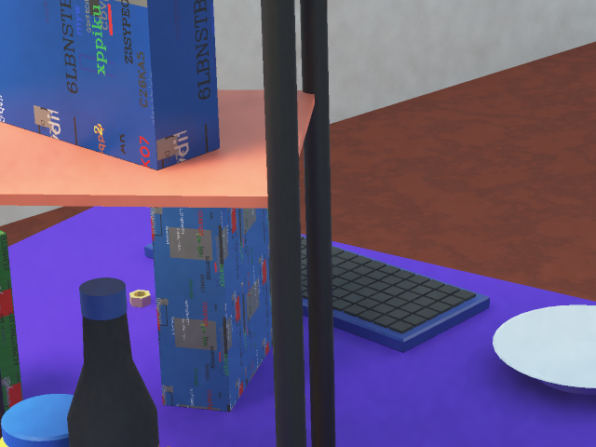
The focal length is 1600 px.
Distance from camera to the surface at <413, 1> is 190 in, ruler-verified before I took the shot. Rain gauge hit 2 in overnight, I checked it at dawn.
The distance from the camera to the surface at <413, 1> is 190 in.
